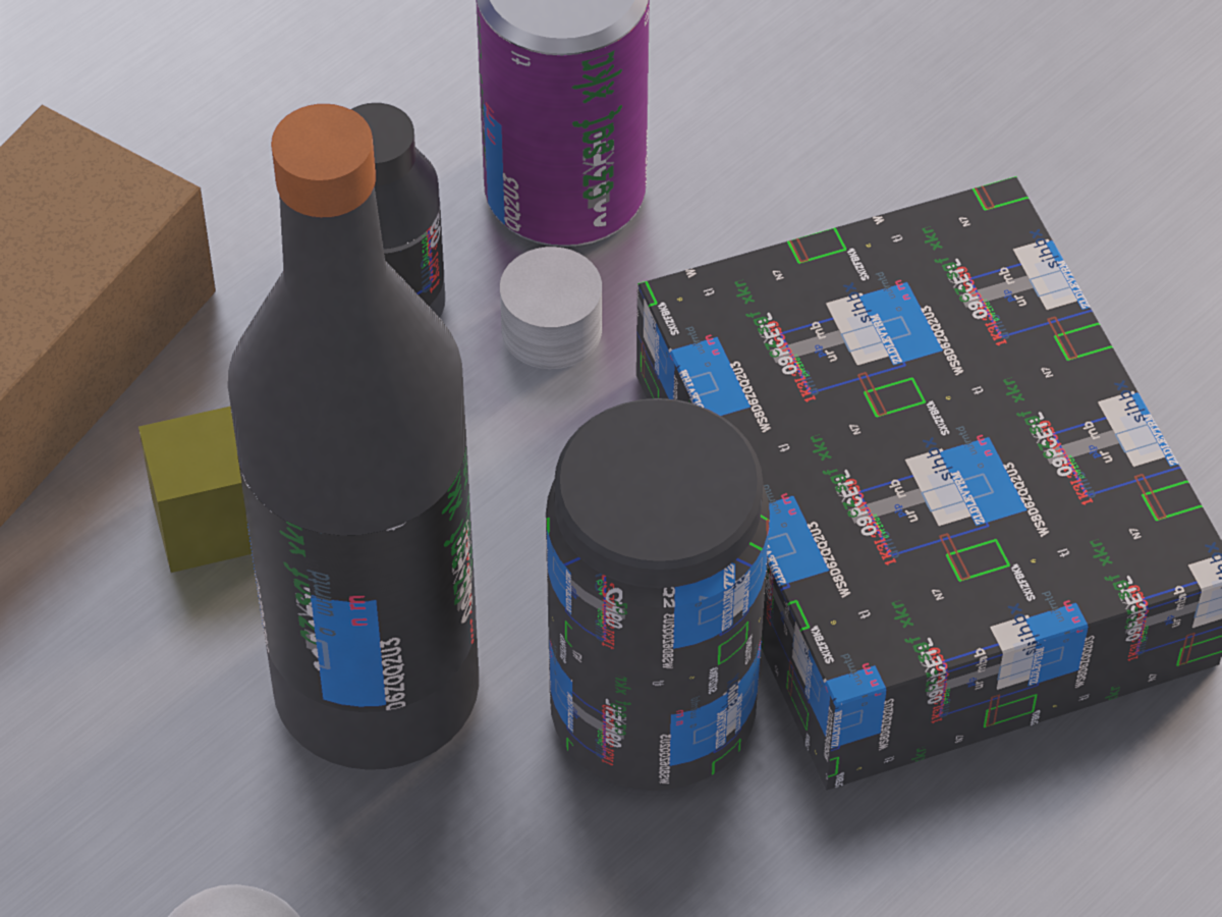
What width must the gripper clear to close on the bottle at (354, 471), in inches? 2.9 inches
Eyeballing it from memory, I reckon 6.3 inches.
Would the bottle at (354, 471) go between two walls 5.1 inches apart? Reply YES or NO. YES
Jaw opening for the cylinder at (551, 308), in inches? 1.5 inches
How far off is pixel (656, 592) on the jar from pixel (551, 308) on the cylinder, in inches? 8.9 inches
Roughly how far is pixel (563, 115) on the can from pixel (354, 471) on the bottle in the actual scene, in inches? 10.5 inches
